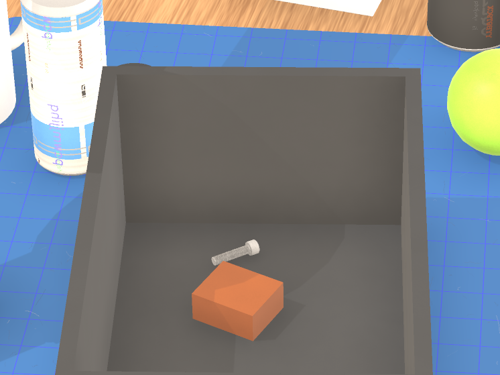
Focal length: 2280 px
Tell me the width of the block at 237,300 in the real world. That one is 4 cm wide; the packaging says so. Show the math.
Real size: about 4.0 cm (from the question)
So the width is 4.0 cm.
